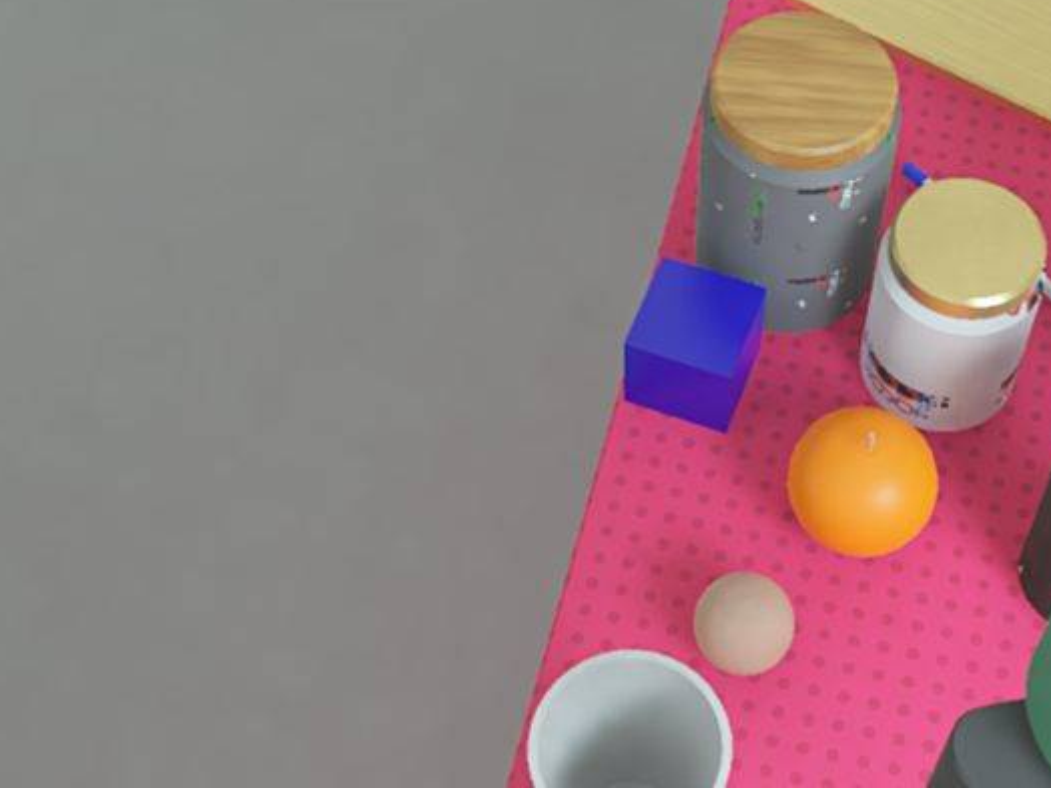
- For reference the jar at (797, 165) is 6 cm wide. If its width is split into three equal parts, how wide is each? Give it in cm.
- 2 cm
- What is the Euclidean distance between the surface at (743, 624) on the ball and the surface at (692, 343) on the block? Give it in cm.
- 9 cm
